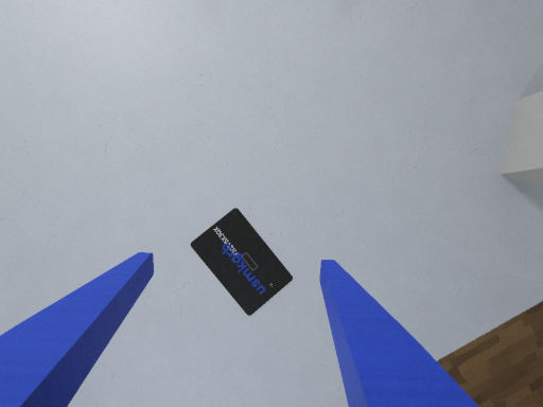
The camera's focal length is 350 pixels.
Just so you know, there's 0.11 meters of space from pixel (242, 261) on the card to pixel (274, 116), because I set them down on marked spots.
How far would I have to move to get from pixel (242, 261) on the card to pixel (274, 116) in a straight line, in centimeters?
It's 11 cm.

